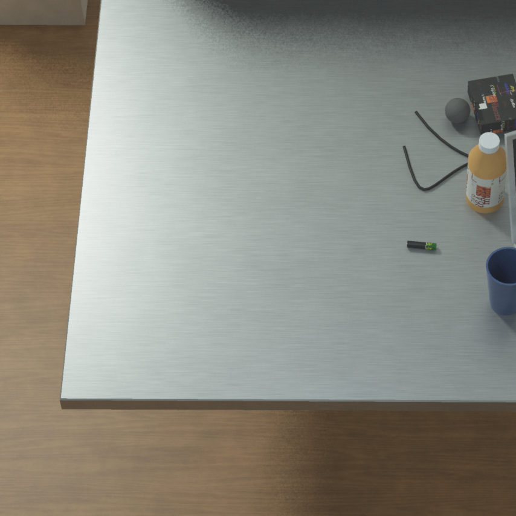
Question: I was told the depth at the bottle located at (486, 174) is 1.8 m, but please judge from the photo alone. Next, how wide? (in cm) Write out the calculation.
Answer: Distance ≈ 308.6 cm
Edge pixels: (467, 171), (505, 174)
Span in pixels = √((505 - 467)² + (174 - 171)²) = 38 px
Focal length ≈ 2080 px
Real span = distance · span in pixels / focal length = 308.6 · 38 / 2080 = 5.6 cm
